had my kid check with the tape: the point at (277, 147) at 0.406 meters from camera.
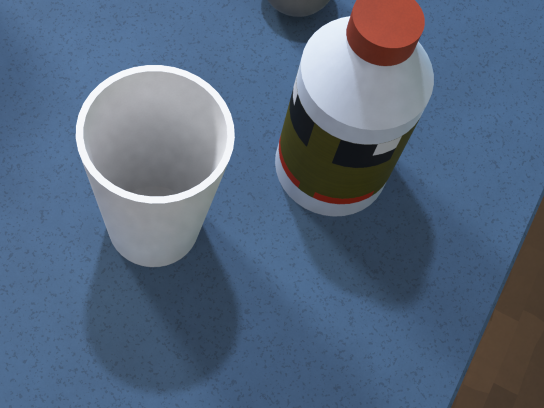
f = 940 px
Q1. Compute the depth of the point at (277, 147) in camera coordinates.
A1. 0.406 meters

